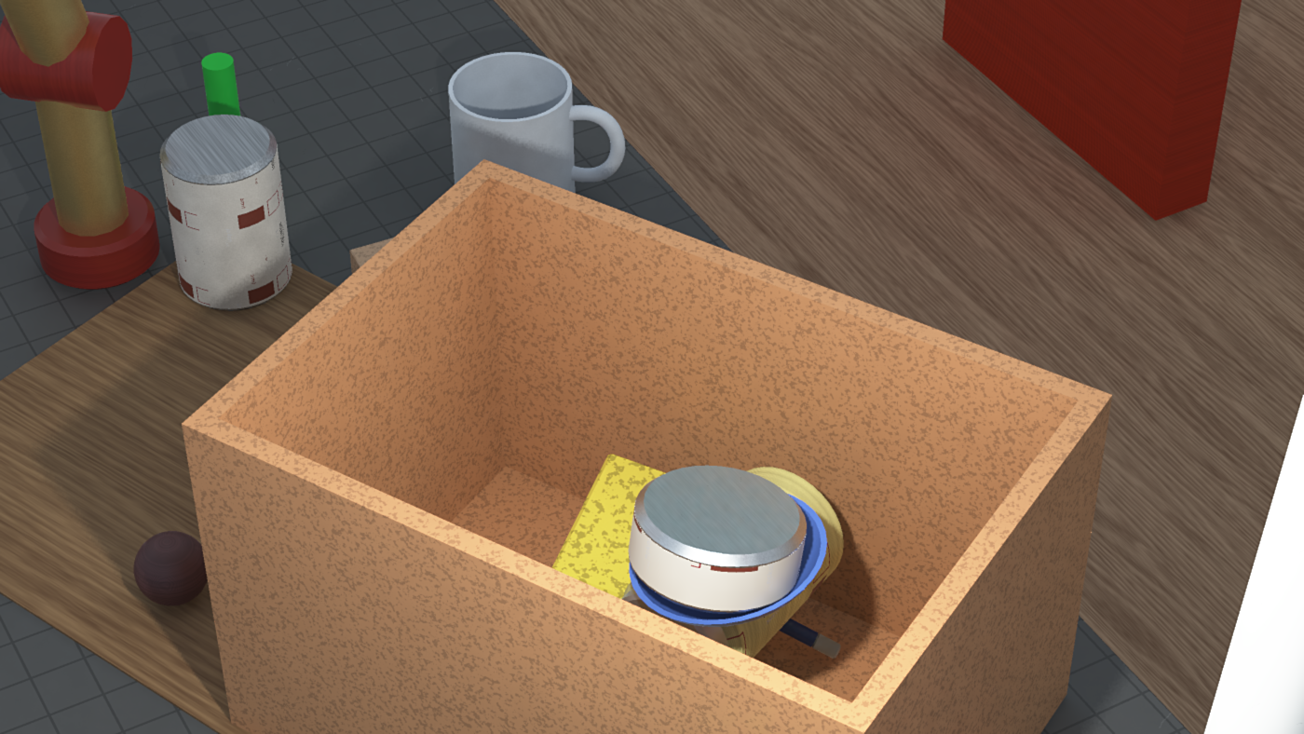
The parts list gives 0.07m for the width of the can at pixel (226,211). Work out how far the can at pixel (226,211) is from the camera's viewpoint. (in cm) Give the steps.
Actual size = 7.0 cm (from the question)
Endpoints: (169, 219), (283, 205)
Apparent size = √((283 − 169)² + (219 − 205)²) = 115 px
Focal length ≈ 2530 px
Distance = focal length × actual size ÷ apparent size = 2530 × 7.0 ÷ 115 = 154.0 cm
